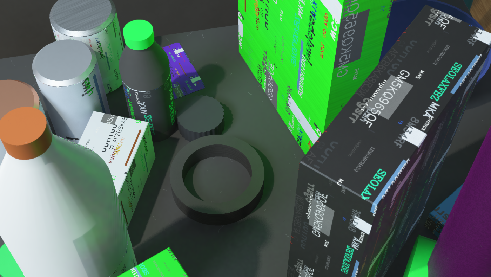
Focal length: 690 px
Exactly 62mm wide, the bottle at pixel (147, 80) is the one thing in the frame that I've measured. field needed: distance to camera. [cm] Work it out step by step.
Physical span ≈ 6.2 cm (from the question)
Opposite edges: (122, 85), (170, 76)
Span in the image = √((170 - 122)² + (85 - 76)²) = 49 px
Distance from the camera = focal length × physical span / span in the image = 690 × 6.2 / 49 = 87.3 cm
